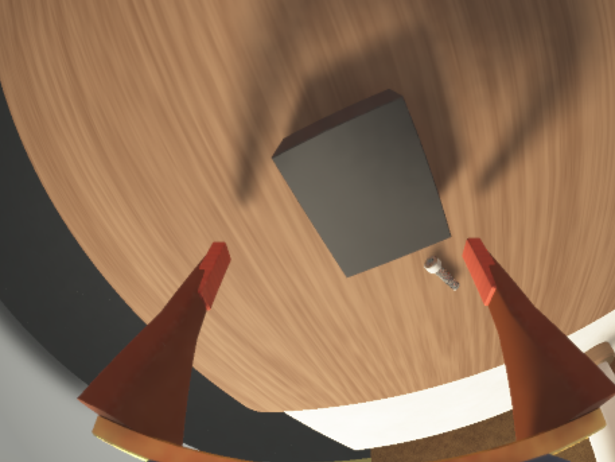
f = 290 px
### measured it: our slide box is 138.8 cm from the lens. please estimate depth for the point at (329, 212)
9.3 cm.

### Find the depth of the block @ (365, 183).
8.7 cm.

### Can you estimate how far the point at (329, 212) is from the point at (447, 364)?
17.4 cm.

